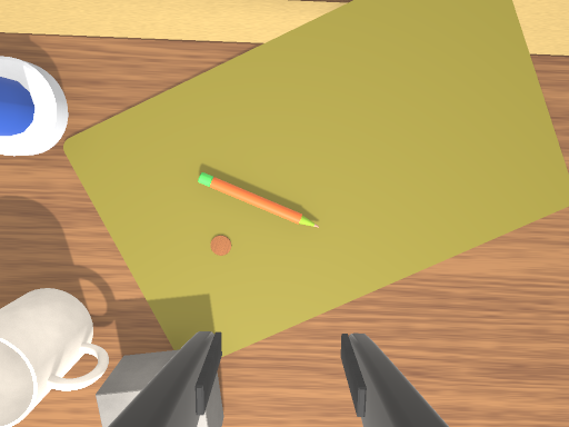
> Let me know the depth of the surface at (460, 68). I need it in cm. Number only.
37.7
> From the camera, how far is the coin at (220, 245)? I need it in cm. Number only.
40.2
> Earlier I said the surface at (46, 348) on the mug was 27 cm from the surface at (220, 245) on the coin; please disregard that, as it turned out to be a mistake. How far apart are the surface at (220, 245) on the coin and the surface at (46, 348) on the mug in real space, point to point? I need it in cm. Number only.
17.9
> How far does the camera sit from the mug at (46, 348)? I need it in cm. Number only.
34.2
